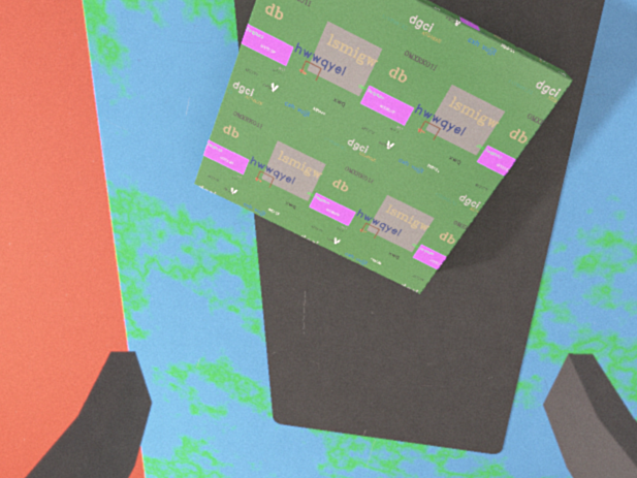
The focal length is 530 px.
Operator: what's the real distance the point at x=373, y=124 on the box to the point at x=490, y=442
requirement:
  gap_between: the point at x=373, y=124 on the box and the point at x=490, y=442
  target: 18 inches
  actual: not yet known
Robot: Approximately 14.6 inches
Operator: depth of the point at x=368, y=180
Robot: Approximately 15.8 inches
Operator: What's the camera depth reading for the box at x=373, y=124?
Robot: Approximately 14.9 inches
